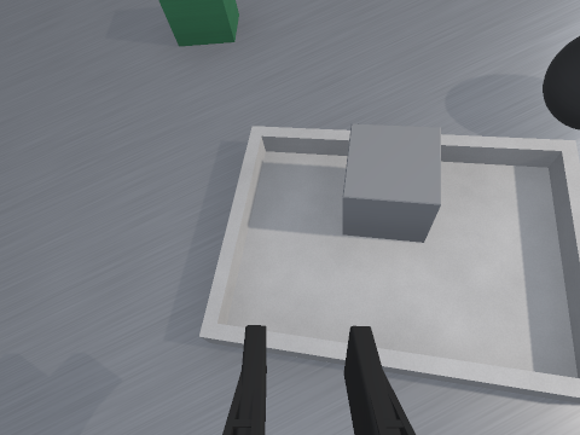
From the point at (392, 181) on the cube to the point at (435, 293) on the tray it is 6.6cm.
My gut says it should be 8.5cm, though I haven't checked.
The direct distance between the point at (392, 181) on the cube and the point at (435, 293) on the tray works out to 6.6cm.
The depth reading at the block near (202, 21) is 31cm.
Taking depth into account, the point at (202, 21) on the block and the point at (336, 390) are 27.9cm apart.
